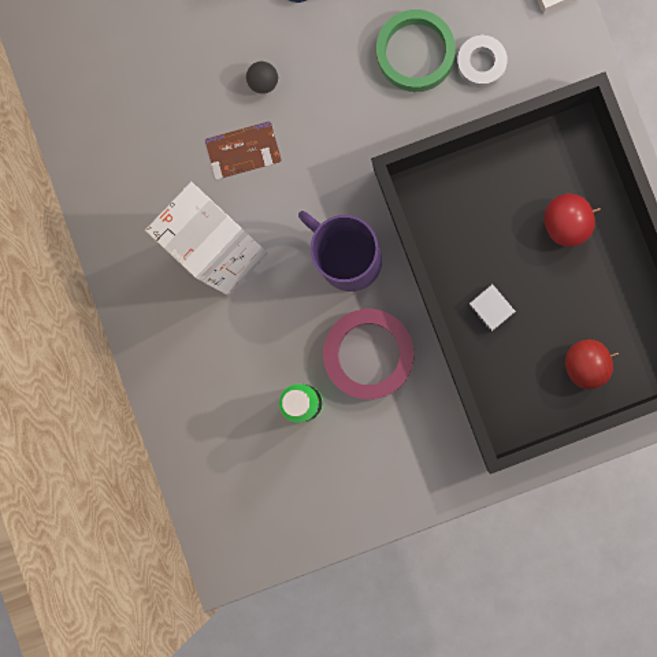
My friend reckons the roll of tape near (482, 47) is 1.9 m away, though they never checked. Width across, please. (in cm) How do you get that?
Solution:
Distance from the camera ≈ 144.5 cm
Endpoints: (457, 61), (507, 61)
Size in the image = 507 - 457 = 50 px
Focal length ≈ 1160 px
Real size = distance from the camera × size in the image / focal length = 144.5 × 50 / 1160 = 6.2 cm
